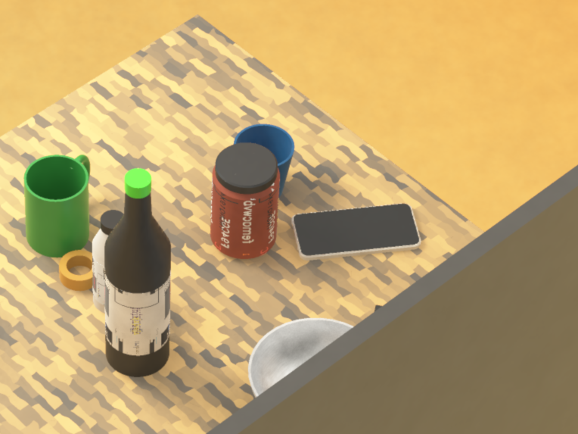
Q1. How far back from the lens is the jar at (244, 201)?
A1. 3.28 metres

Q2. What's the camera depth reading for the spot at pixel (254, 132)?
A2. 3.42 metres

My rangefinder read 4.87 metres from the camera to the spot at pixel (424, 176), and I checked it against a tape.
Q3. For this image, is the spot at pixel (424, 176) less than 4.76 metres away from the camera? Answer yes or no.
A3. no

